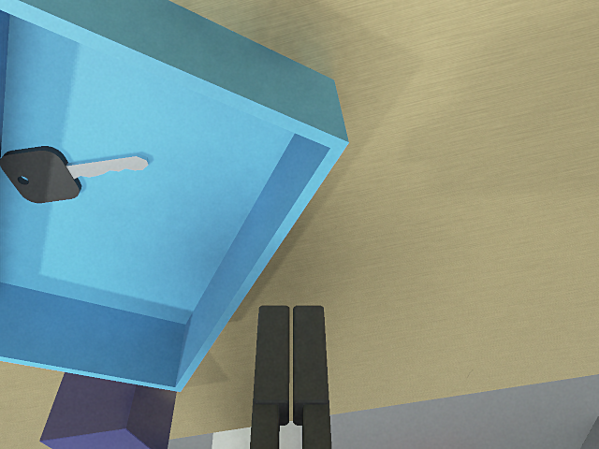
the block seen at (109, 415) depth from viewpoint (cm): 23
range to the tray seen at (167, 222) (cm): 18.8
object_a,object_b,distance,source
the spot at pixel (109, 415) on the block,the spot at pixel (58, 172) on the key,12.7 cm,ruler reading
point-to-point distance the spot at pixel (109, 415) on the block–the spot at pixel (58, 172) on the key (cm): 12.7
